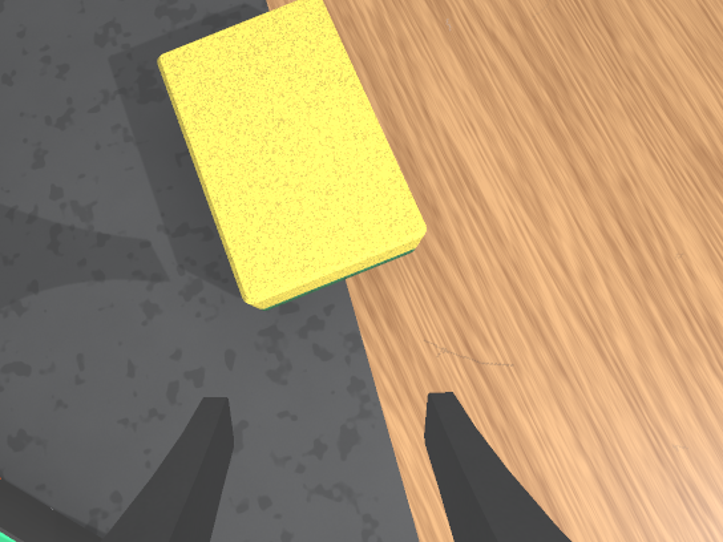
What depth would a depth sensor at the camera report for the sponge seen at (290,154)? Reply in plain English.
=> The camera is 0.157m from the sponge seen at (290,154).
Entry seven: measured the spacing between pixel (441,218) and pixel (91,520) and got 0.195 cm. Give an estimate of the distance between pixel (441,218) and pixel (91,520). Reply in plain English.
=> 0.195 cm can't be right. It looks like about 0.195m.
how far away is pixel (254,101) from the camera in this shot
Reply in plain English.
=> Pixel (254,101) sits about 0.161m away.
